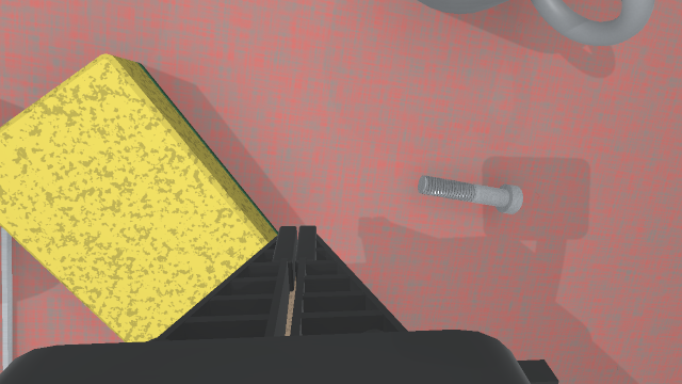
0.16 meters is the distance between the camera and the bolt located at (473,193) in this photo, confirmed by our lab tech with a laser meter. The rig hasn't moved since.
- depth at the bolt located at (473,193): 0.16 meters
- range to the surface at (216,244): 0.126 meters
